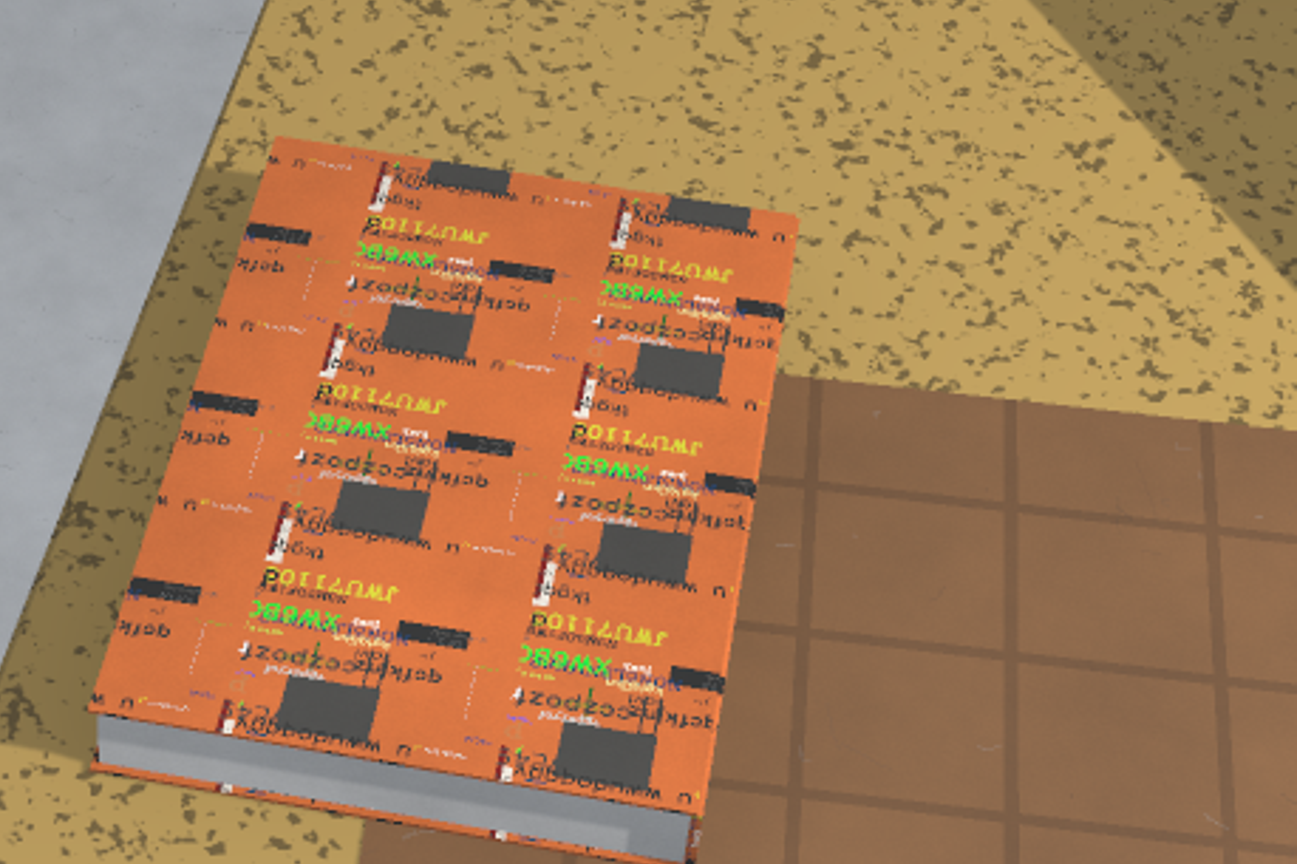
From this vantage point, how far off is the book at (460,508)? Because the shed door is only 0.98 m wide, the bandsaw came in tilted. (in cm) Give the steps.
True size ≈ 12.7 cm
Edge pixels: (173, 452), (746, 545)
Size in pixels = sqrt((746 - 173)^2 + (545 - 452)^2) = 580 px
Focal length ≈ 3590 px
Distance = focal length * true size / size in pixels = 3590 * 12.7 / 580 = 78.6 cm
